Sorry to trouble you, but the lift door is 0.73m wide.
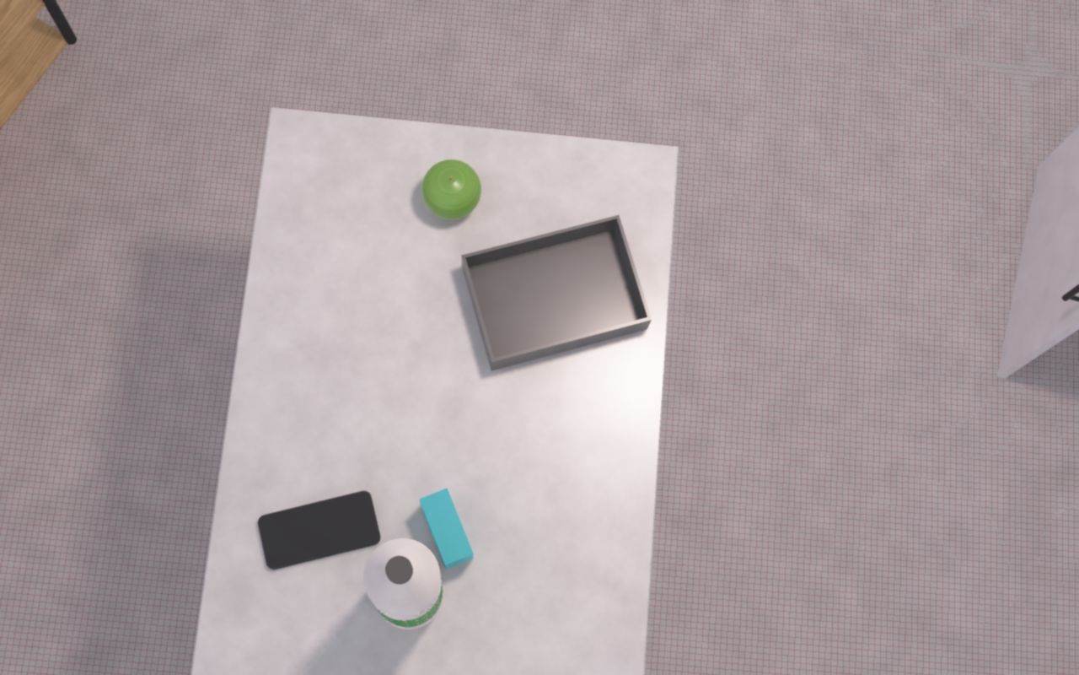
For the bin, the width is 0.2m.
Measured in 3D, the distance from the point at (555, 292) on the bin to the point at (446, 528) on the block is 0.4m.
